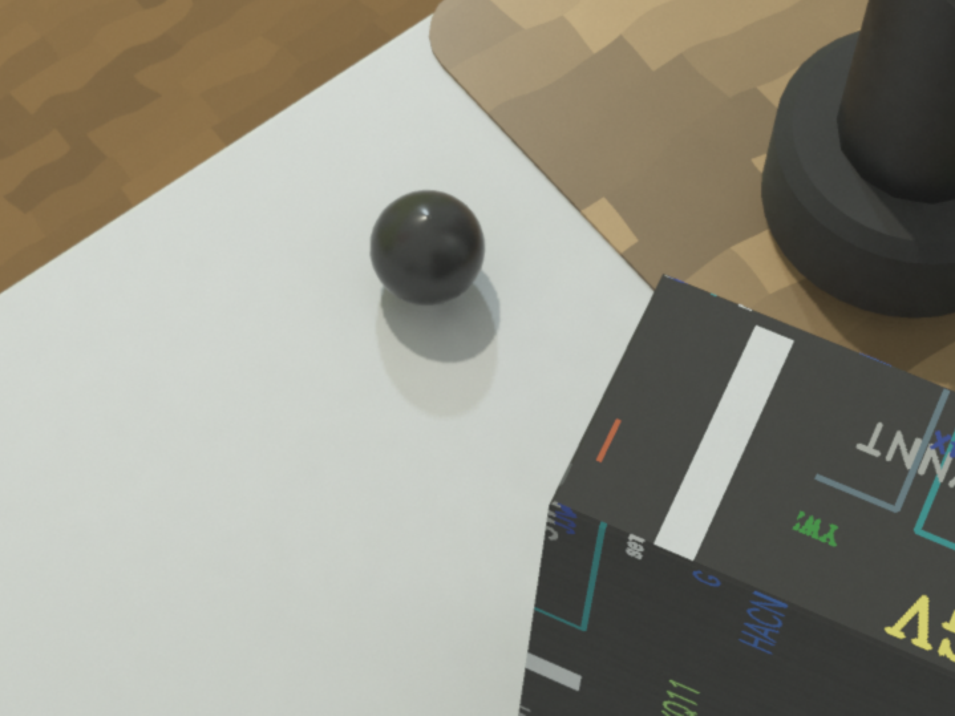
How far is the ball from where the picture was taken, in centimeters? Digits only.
71.5
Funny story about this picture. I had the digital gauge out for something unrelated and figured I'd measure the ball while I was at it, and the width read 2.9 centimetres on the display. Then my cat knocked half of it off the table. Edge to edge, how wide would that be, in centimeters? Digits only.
2.9
